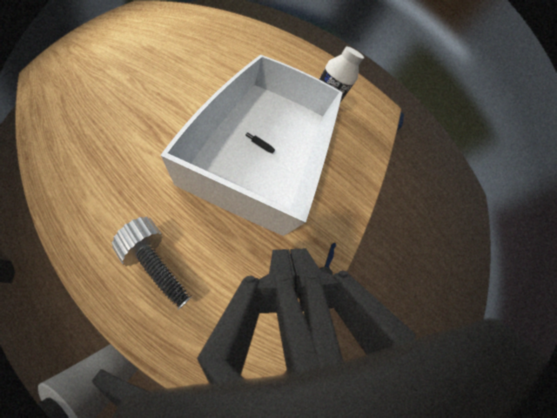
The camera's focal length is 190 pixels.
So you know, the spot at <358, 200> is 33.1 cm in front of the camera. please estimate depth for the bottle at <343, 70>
around 28.2 cm
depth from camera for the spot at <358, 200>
33.1 cm
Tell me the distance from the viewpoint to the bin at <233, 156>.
around 28.5 cm
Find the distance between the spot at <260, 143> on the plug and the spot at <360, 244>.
around 171.7 cm
